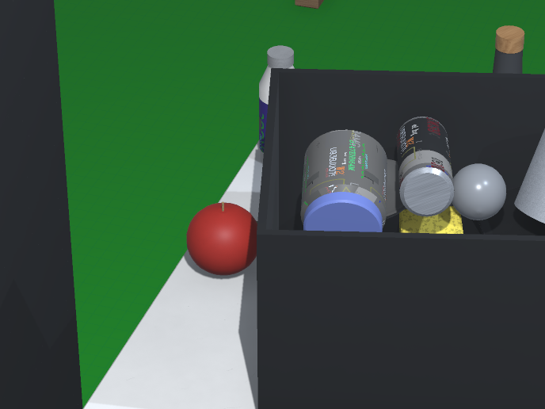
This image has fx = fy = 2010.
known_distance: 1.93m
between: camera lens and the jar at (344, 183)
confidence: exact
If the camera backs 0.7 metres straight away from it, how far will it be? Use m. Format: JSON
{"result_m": 2.63}
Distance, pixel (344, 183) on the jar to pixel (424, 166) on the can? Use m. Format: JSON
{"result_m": 0.08}
